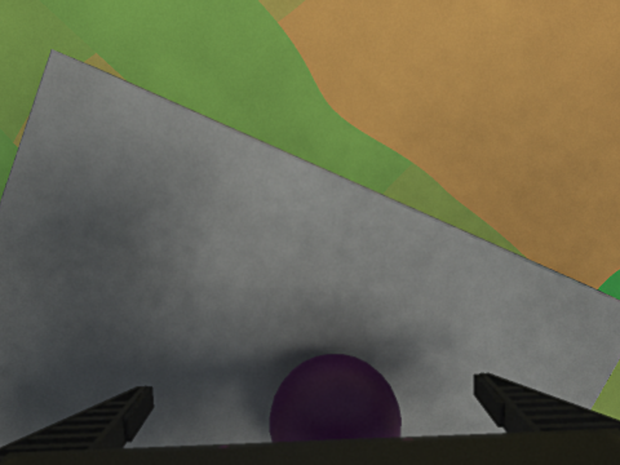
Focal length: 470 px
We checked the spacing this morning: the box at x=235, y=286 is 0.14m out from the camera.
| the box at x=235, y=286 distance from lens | 0.14m |
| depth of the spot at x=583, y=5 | 0.16m |
